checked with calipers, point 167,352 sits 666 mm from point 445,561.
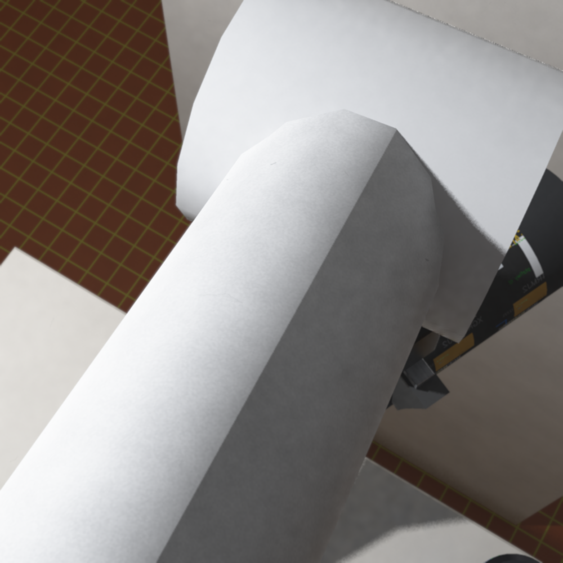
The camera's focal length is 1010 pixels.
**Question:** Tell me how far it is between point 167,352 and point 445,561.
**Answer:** 666 mm

